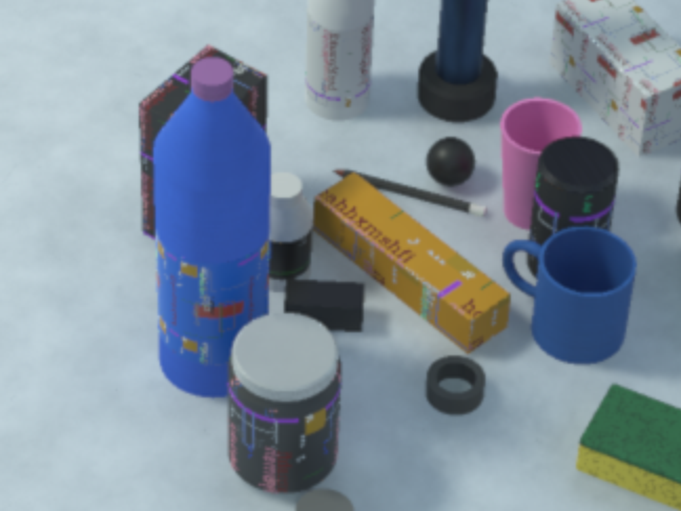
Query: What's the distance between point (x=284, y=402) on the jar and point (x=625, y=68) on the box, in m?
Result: 0.51m
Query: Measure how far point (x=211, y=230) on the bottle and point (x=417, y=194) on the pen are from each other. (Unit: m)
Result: 0.34m
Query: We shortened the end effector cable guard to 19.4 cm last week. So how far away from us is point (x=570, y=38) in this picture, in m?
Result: 2.42m
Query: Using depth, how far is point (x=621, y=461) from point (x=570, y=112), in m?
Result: 0.33m
